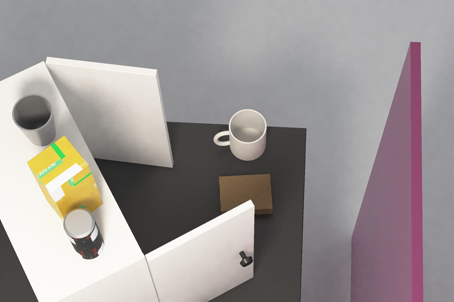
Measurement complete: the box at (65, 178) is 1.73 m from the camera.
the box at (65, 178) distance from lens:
1.73 m.
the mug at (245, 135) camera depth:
2.48 m.
